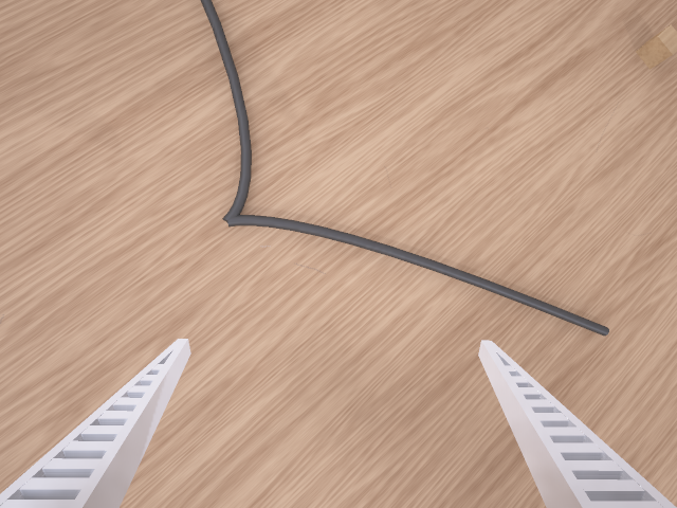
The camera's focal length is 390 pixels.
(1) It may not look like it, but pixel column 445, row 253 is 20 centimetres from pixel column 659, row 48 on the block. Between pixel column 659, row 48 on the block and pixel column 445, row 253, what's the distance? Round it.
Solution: 20 centimetres
